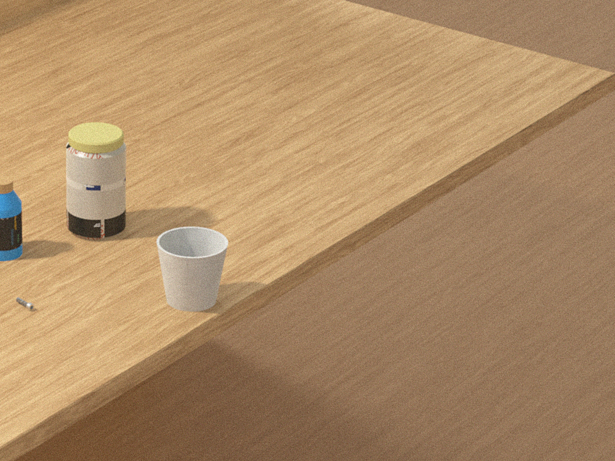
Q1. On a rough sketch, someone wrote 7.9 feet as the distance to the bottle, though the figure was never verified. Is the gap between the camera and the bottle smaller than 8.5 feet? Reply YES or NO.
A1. NO.

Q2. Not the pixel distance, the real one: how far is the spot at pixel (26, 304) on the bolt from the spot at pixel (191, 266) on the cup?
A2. Around 0.7 feet.

